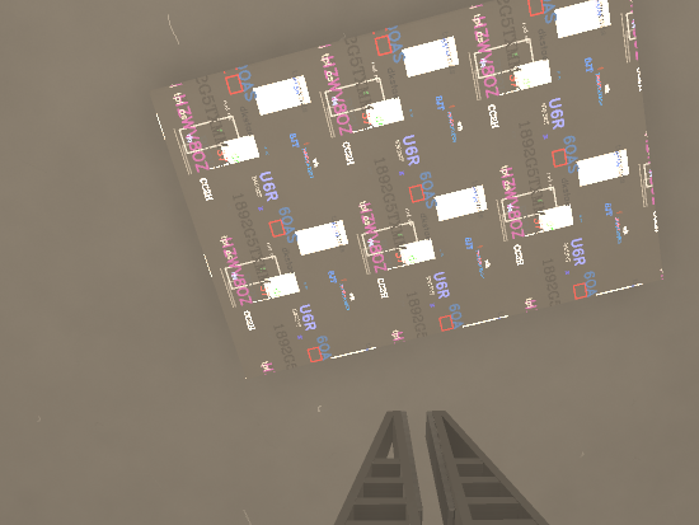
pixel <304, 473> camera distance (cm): 40.1
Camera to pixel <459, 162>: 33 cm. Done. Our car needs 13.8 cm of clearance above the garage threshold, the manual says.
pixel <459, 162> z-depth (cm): 33
